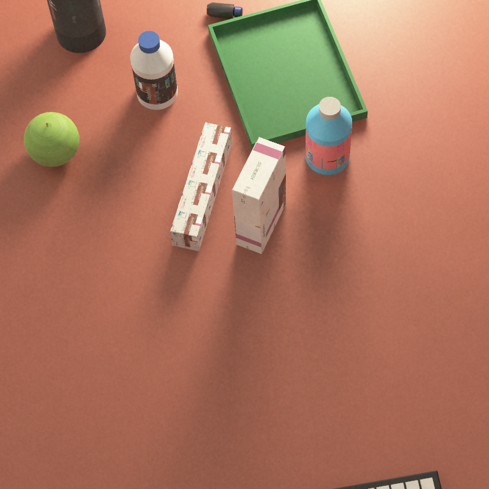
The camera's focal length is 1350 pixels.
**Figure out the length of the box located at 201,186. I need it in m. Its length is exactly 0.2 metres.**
0.2 metres

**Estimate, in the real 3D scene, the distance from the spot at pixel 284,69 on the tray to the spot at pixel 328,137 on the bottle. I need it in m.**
~0.2 metres

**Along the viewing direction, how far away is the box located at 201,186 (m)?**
~2 metres

